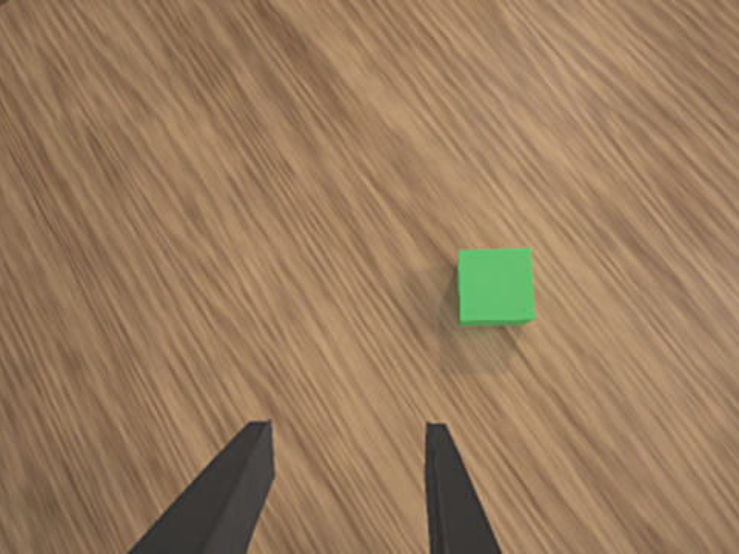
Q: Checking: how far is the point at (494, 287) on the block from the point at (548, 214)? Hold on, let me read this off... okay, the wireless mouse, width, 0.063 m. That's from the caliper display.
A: 0.061 m
